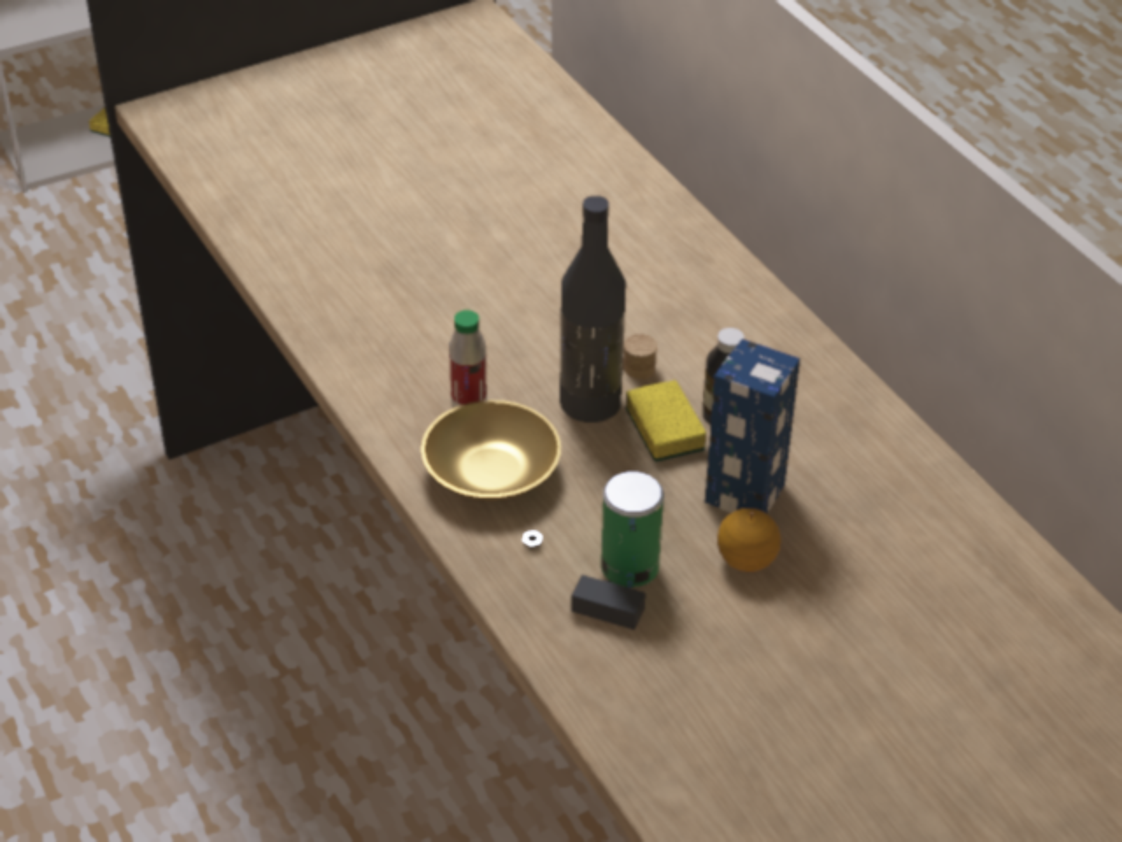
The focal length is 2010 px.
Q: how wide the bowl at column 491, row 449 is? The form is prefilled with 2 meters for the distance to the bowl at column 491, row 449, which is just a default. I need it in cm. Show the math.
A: Depth ≈ 235.1 cm
Edges: (423, 449), (560, 449)
Apparent size = 560 - 423 = 137 px
Real size = depth × apparent size / focal length = 235.1 × 137 / 2010 = 16.0 cm
